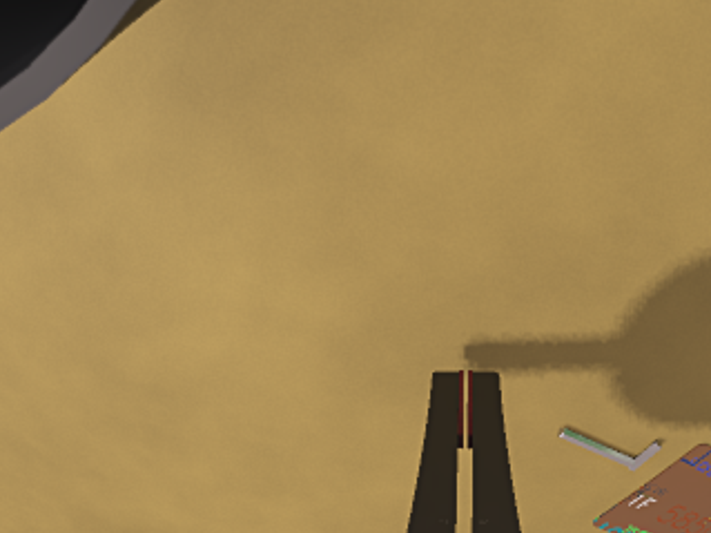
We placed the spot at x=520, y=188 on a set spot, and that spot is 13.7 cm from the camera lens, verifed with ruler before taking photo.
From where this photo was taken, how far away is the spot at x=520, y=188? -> 13.7 cm.
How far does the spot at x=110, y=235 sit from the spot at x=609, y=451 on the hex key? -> Approximately 16 cm.
